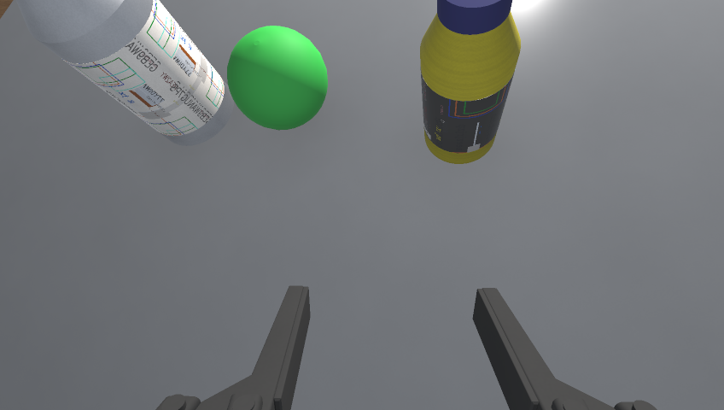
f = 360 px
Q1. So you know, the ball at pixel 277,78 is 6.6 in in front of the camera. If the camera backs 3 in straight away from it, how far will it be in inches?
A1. 9.6 in

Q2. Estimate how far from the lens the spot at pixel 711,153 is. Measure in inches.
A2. approx. 6.4 in

